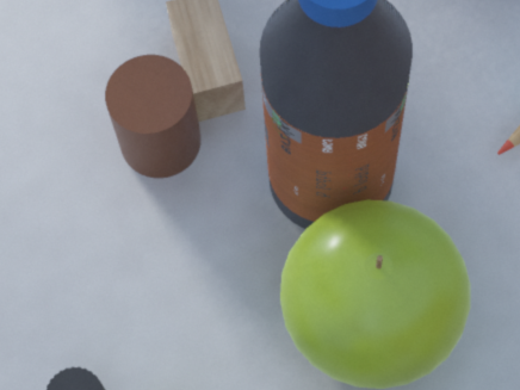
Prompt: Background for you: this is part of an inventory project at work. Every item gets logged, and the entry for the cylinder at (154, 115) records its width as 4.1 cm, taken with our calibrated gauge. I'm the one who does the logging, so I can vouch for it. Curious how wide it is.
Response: 4.1 cm

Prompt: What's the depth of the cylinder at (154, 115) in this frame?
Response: ~64 cm

